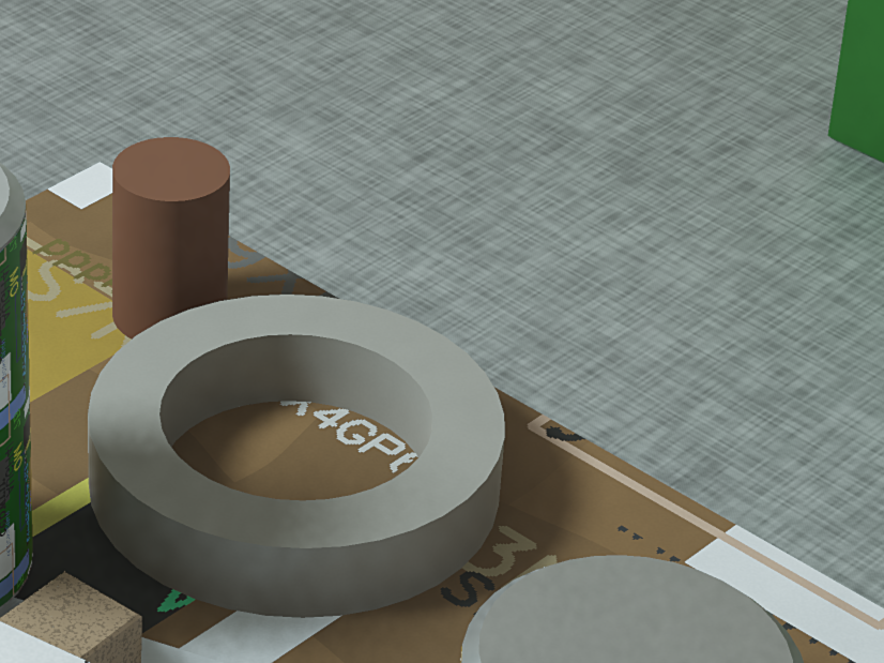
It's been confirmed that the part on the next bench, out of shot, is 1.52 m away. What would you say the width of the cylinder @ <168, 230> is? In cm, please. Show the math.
Distance from the camera ≈ 93.1 cm
Endpoints: (112, 238), (228, 238)
Size in the image = 228 - 112 = 116 px
Focal length ≈ 3160 px
Physical size = distance from the camera × size in the image / focal length = 93.1 × 116 / 3160 = 3.4 cm
